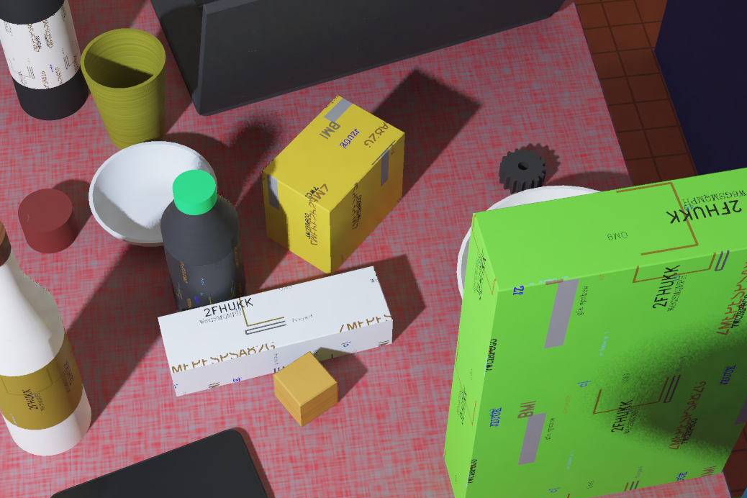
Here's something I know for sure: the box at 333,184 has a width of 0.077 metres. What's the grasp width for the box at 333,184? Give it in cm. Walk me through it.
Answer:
True span ≈ 7.7 cm (from the question)
Answer: 7.7 cm
